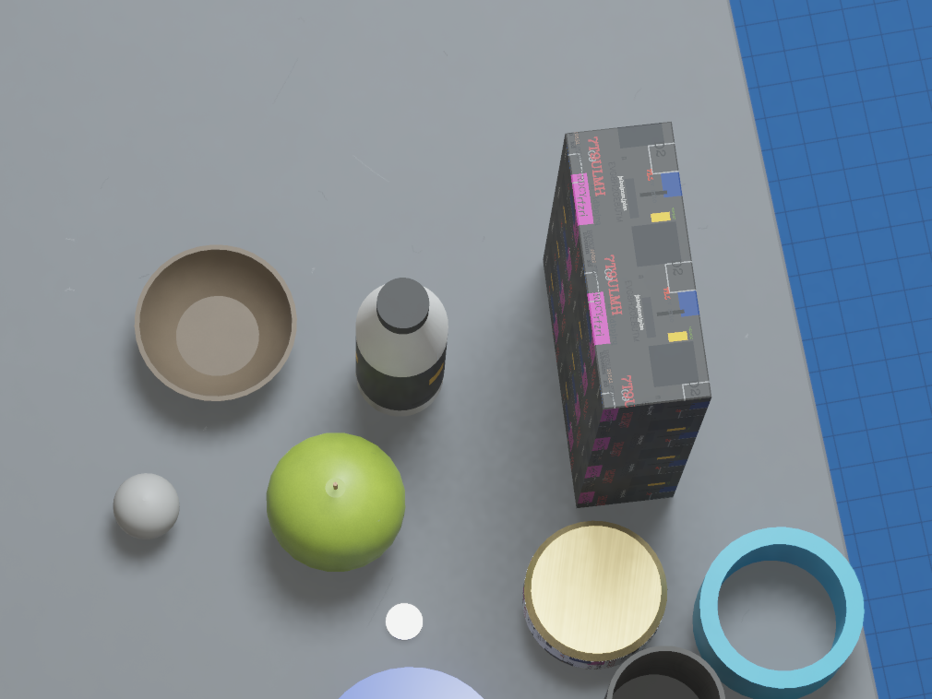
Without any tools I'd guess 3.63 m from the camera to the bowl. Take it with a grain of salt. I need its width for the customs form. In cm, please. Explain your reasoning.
Depth ≈ 217.0 cm
Edges: (135, 322), (296, 322)
Apparent size = 296 - 135 = 161 px
Focal length ≈ 3600 px
True size = depth * apparent size / focal length = 217.0 * 161 / 3600 = 9.7 cm
